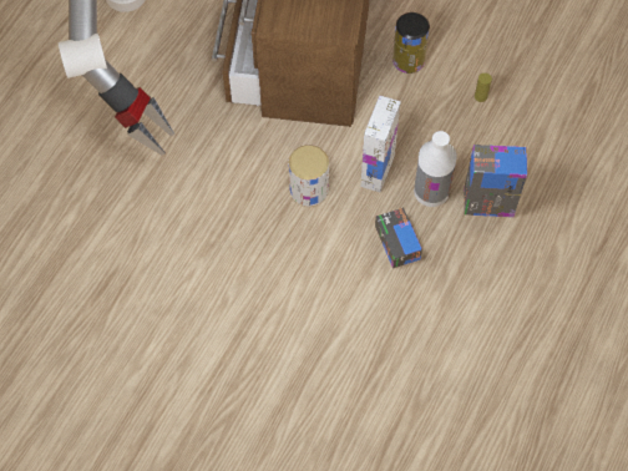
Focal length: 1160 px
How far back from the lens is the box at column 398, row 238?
Somewhere near 7 ft.
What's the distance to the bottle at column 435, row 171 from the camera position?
The camera is 6.9 ft from the bottle at column 435, row 171.
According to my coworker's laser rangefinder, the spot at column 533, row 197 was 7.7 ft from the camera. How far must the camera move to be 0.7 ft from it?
Going by the figure you gave, it's 7 ft.
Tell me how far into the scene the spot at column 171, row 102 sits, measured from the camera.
The depth is 8 ft.
